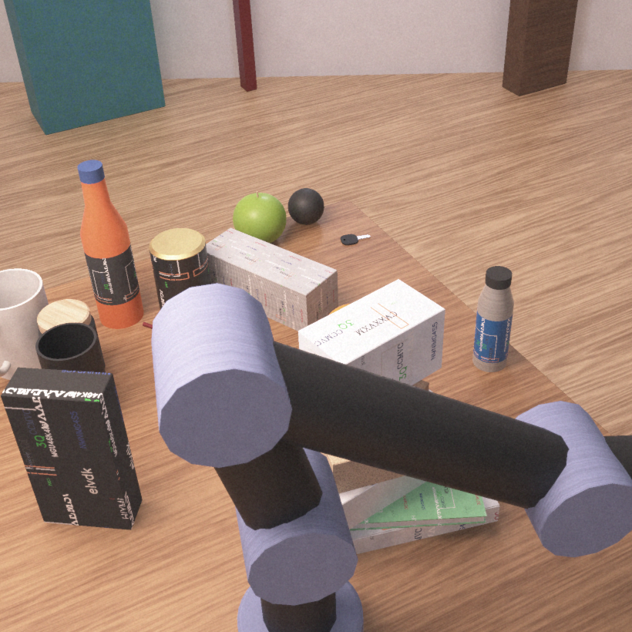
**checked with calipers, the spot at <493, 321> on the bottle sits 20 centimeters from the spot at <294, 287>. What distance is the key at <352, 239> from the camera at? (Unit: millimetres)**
roughly 1037 millimeters

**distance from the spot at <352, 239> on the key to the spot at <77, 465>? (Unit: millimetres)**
roughly 476 millimeters

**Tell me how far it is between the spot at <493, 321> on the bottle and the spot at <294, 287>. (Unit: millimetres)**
200 millimeters

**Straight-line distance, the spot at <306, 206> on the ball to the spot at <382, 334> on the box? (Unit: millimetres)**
roughly 454 millimeters

